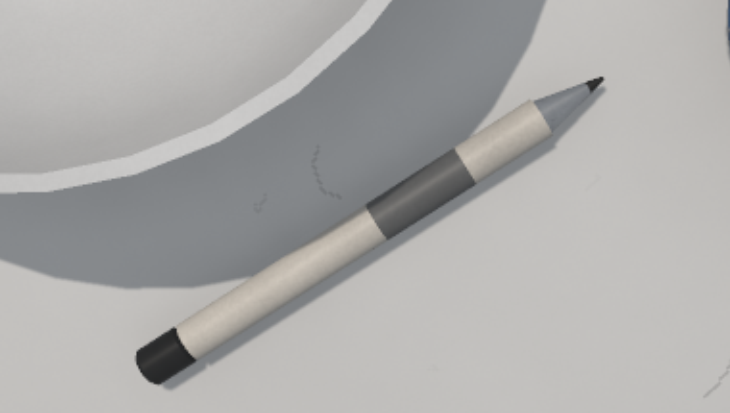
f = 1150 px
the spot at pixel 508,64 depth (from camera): 236 mm
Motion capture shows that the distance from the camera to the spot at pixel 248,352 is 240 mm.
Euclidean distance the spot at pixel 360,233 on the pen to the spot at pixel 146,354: 50 mm
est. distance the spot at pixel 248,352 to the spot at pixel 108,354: 30 mm
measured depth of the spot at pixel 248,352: 240 mm
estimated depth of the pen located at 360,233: 227 mm
